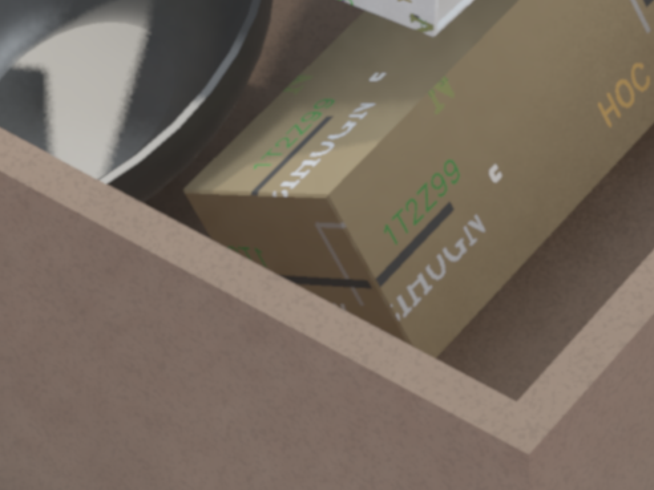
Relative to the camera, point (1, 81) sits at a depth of 131.1 cm.
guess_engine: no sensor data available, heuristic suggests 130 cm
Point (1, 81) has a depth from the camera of 131.1 cm.
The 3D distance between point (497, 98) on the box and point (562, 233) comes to 7.8 cm.
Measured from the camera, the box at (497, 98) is 120.1 cm away.
